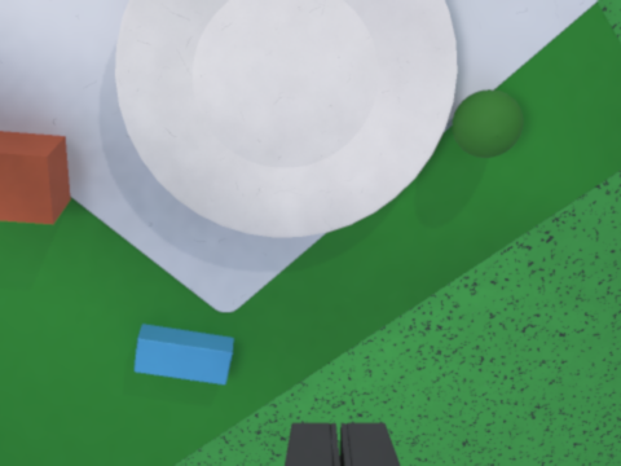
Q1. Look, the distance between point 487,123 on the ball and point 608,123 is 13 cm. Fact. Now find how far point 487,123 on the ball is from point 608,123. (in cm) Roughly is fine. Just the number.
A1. 13

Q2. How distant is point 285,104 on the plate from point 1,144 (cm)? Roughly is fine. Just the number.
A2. 22

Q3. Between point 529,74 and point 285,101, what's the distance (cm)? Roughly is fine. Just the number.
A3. 19

